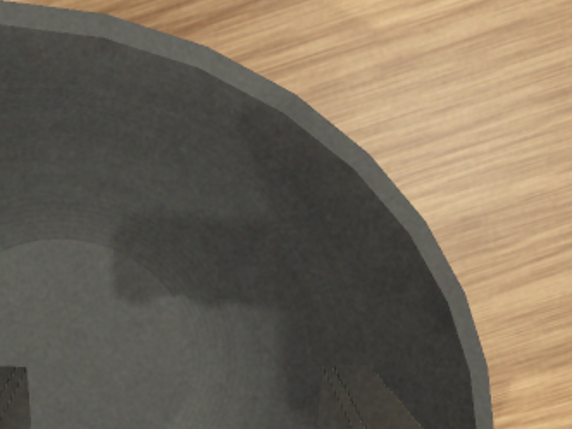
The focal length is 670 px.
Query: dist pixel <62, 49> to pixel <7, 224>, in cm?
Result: 6.2 centimetres
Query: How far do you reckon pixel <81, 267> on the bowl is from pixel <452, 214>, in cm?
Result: 9.2 centimetres
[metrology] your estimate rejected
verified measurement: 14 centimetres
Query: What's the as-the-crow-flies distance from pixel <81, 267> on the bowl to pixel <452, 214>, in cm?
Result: 14 centimetres
